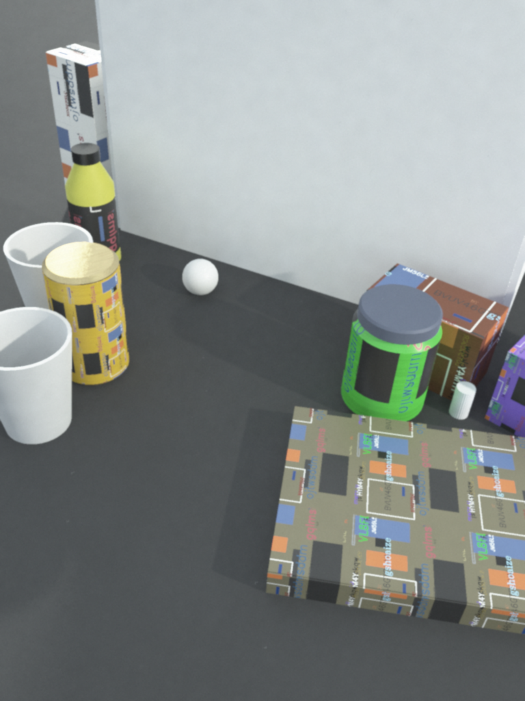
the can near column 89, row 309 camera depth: 59.8 cm.
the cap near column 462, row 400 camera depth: 63 cm.
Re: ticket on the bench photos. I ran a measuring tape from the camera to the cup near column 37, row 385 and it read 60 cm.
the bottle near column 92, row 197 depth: 82.5 cm.
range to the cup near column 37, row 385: 60 cm.
